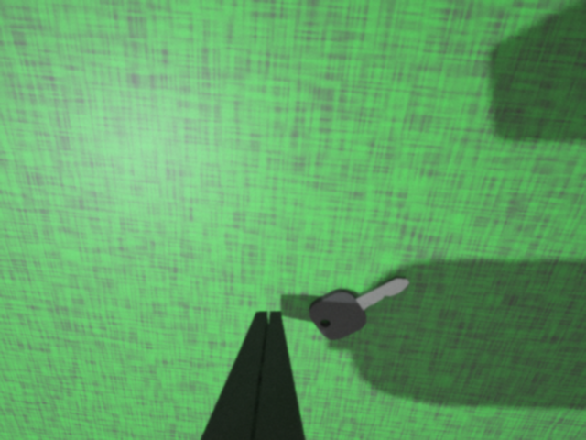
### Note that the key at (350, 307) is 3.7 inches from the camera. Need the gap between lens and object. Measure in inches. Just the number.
3.7

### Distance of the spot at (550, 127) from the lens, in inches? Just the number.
2.9

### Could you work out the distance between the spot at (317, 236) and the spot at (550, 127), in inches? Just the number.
2.8

